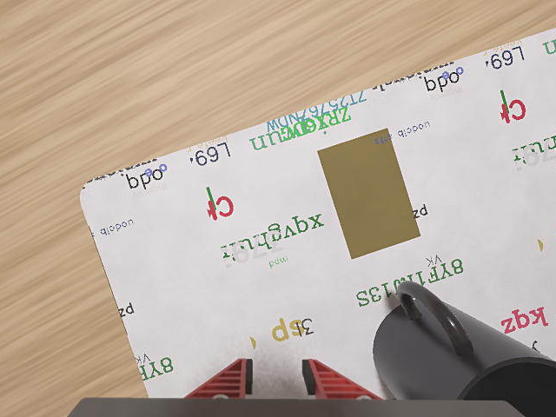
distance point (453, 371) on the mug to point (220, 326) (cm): 17
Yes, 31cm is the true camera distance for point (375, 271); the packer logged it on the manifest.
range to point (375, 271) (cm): 31
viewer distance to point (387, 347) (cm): 29
